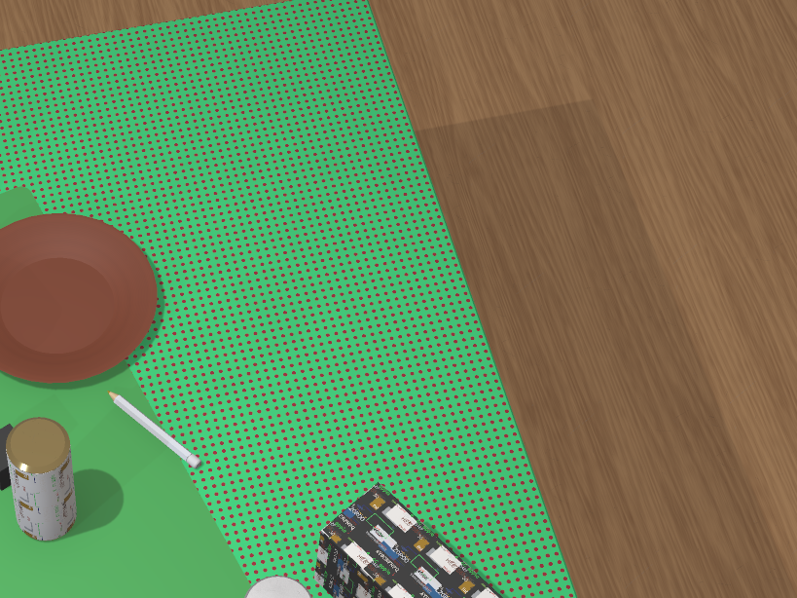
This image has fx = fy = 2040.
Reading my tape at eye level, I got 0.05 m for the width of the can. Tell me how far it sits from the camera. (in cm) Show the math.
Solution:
True span = 5.0 cm (from the question)
Opposite edges: (10, 483), (72, 474)
Span in pixels = sqrt((72 - 10)^2 + (483 - 474)^2) = 63 px
Depth = focal length * true span / span in pixels = 2040 * 5.0 / 63 = 161.9 cm
